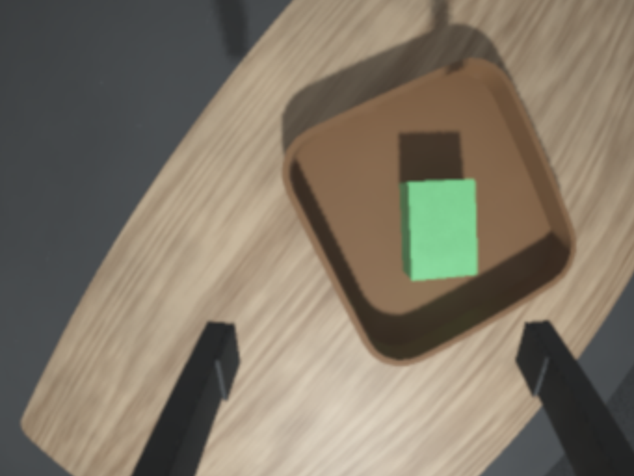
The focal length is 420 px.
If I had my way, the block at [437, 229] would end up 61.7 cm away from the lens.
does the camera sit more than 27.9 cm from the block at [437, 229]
no

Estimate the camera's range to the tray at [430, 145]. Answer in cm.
The camera is 22.5 cm from the tray at [430, 145].

